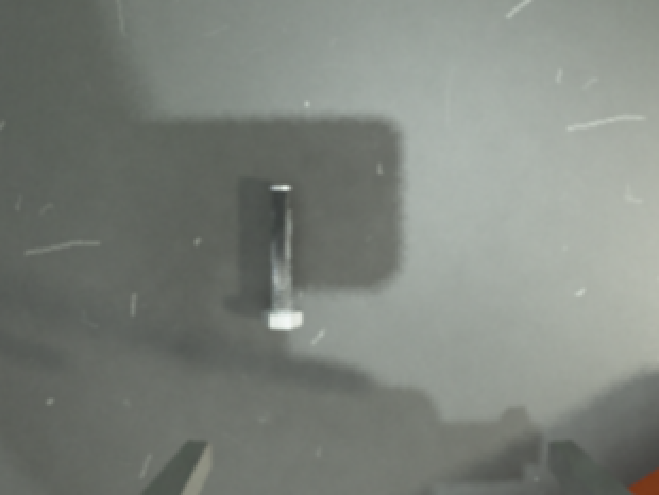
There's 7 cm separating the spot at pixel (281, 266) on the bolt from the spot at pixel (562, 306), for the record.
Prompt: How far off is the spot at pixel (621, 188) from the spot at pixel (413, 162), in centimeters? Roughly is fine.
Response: About 5 cm

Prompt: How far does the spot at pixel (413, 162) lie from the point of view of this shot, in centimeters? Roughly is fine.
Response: About 14 cm

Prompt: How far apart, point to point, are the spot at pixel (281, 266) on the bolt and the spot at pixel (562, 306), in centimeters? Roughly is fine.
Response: 7 cm

